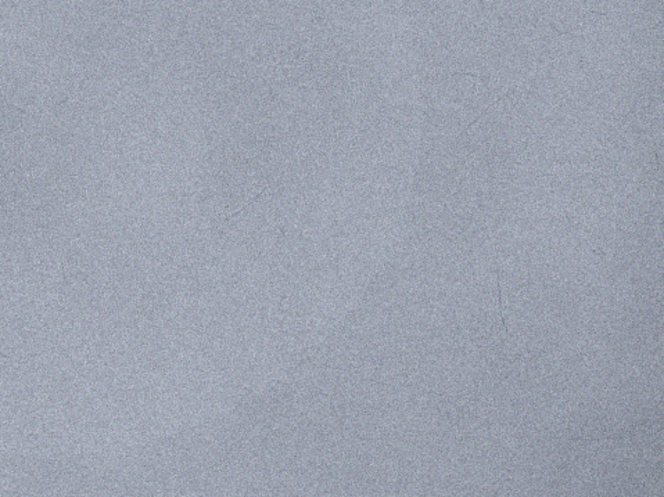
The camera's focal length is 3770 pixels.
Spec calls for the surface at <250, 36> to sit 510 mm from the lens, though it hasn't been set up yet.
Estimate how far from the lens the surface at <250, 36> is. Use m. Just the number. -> 0.393
